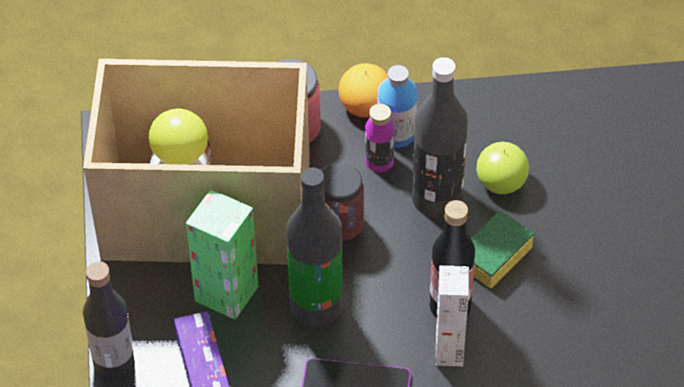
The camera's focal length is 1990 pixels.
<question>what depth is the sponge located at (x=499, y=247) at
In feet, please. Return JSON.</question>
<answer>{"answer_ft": 9.5}</answer>
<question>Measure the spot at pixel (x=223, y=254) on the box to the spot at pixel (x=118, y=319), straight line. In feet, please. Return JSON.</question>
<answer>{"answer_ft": 0.6}</answer>
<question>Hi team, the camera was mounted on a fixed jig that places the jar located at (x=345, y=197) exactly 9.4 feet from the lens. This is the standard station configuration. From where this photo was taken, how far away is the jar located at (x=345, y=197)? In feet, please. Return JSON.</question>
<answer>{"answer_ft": 9.4}</answer>
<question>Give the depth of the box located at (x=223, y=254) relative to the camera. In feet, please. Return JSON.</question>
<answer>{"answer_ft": 9}</answer>
